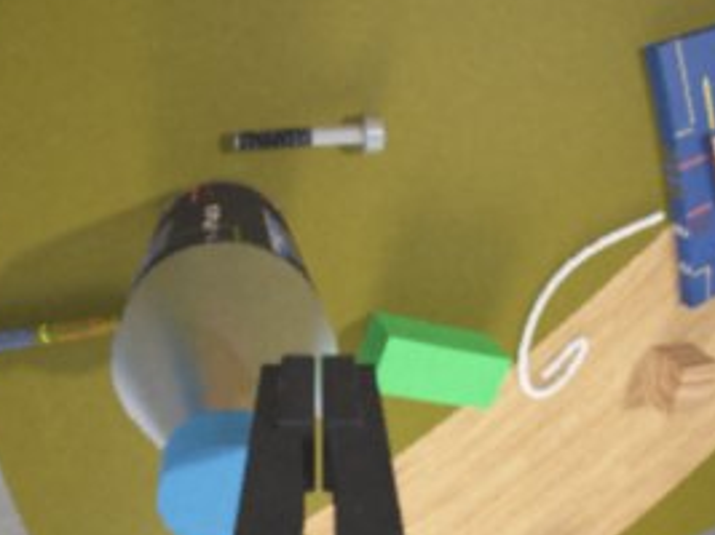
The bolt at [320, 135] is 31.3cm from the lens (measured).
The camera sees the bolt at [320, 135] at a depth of 31.3cm.
